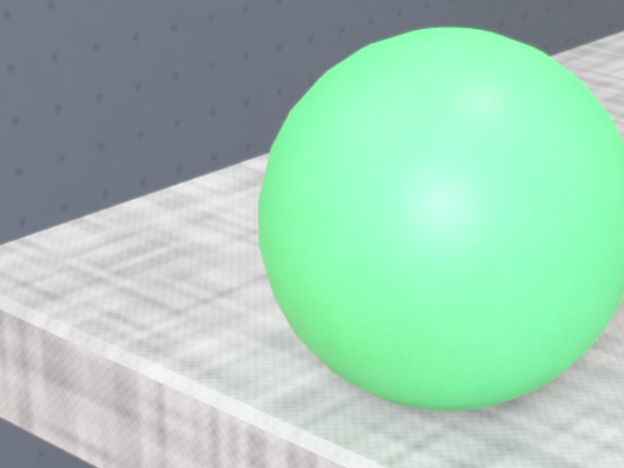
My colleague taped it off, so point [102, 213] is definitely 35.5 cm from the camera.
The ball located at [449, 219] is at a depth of 23.5 cm.
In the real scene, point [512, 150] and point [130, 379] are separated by 9 cm, point to point.
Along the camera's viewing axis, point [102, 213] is 35.5 cm out.
